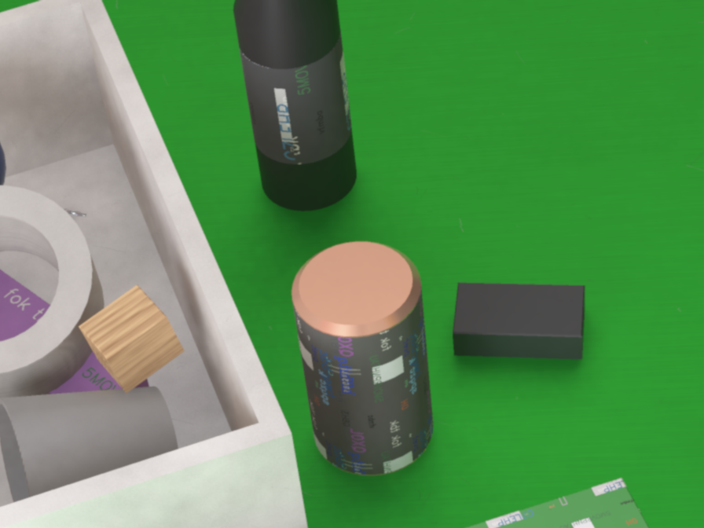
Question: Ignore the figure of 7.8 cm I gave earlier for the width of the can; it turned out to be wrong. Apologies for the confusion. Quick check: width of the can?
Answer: 6.4 cm

